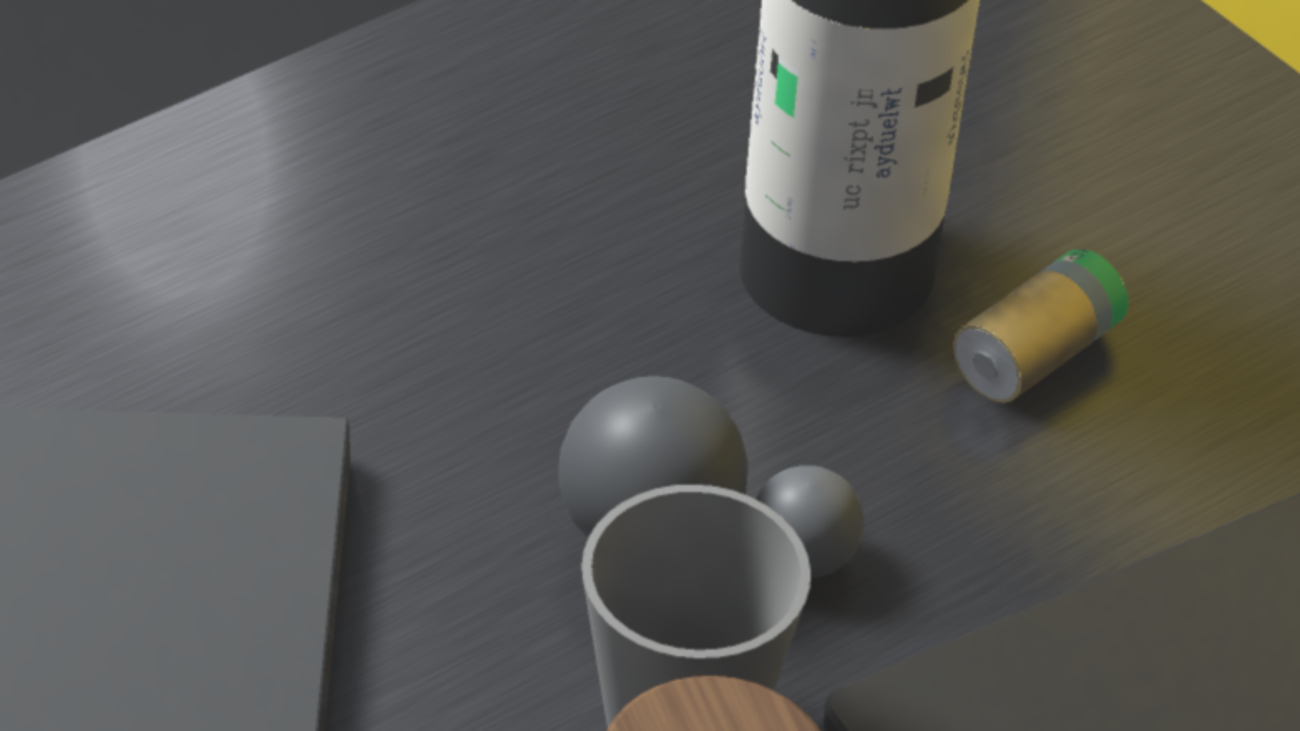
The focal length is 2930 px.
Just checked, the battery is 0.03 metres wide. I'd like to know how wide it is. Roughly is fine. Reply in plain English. Edge to edge, the battery spans 0.03 metres.
